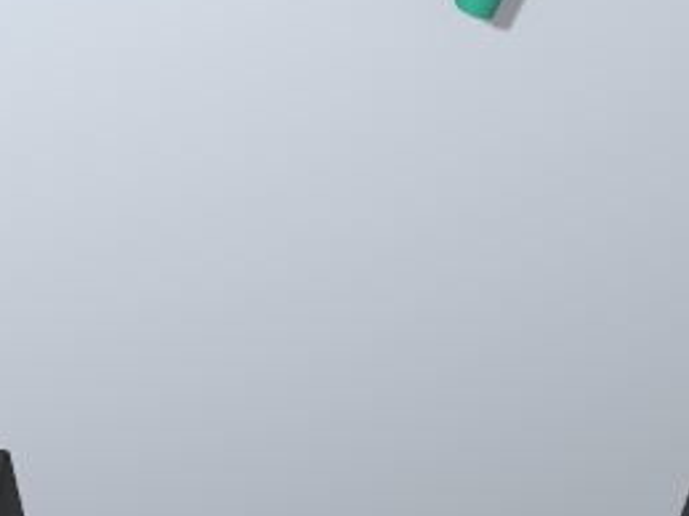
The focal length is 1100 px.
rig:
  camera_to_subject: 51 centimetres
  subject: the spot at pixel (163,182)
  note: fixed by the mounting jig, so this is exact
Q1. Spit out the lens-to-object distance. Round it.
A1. The camera is 51 centimetres from the spot at pixel (163,182).

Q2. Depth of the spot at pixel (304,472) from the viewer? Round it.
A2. That's 67 centimetres.

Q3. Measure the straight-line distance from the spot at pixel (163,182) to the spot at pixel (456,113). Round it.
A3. 14 centimetres

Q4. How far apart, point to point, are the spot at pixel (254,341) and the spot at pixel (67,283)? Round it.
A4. 10 centimetres

